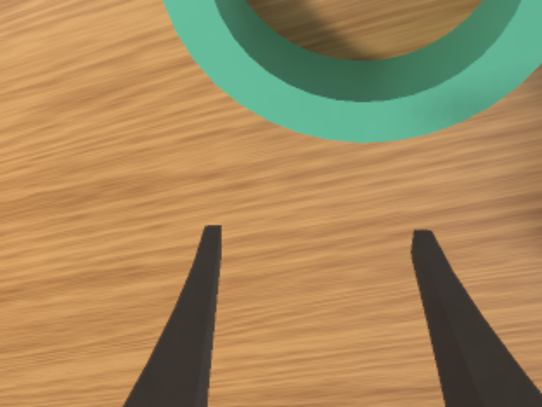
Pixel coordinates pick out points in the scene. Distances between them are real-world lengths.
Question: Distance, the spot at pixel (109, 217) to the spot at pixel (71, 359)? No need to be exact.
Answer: About 9 centimetres.

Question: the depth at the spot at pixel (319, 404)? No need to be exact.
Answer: About 30 centimetres.

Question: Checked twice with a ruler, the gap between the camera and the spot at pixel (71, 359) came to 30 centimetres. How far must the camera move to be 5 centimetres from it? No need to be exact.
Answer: 25 centimetres.

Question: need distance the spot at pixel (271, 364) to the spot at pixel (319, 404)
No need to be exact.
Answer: About 3 centimetres.

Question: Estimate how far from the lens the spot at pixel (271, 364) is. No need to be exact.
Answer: About 29 centimetres.

